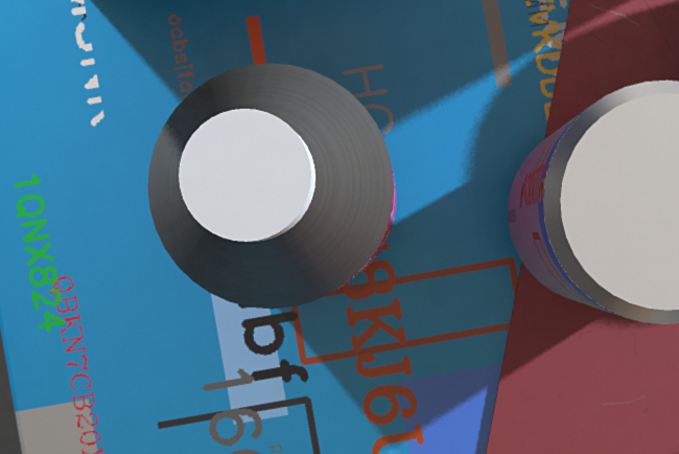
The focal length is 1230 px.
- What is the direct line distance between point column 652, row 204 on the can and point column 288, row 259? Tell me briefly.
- I get 9.8 cm.
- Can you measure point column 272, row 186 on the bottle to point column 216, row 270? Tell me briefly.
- Somewhere around 4.9 cm.
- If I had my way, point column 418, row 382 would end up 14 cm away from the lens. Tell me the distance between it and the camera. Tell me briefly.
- That's 45.1 cm.
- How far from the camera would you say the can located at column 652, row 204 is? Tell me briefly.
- Somewhere near 32.4 cm.
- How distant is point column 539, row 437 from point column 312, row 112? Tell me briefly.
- They're about 18.8 cm apart.
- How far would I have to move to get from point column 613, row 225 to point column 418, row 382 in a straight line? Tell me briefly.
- Around 14.5 cm, point to point.
